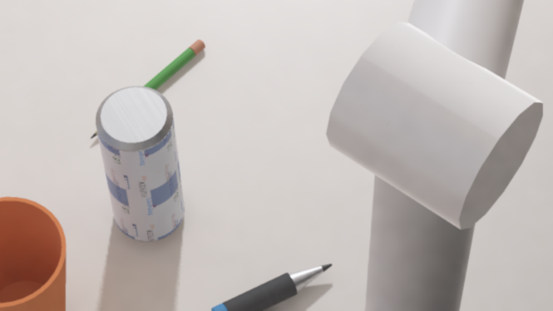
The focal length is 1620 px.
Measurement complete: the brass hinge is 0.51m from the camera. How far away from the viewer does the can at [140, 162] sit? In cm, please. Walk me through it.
Physical size ≈ 5.2 cm
Endpoints: (104, 170), (178, 157)
Size in the image = √((178 − 104)² + (170 − 157)²) = 75 px
Depth = focal length × physical size / size in the image = 1620 × 5.2 / 75 = 112.3 cm
